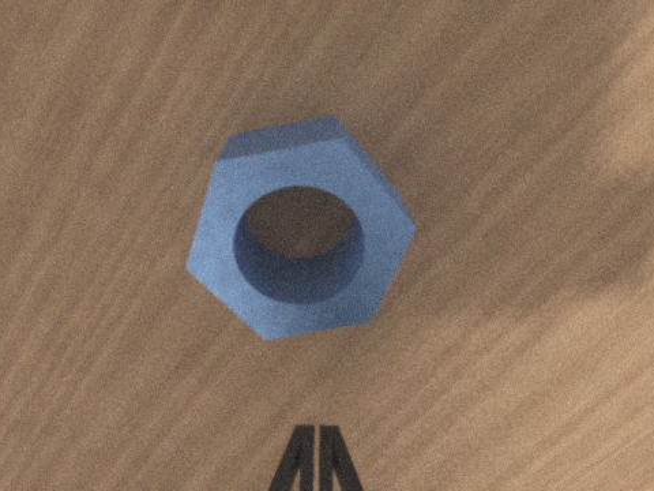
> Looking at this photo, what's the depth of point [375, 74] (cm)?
8.4
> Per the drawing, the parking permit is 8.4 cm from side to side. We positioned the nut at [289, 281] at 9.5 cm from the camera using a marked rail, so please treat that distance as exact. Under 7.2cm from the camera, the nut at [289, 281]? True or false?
False.
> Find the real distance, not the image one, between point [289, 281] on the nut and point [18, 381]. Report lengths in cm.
7.3
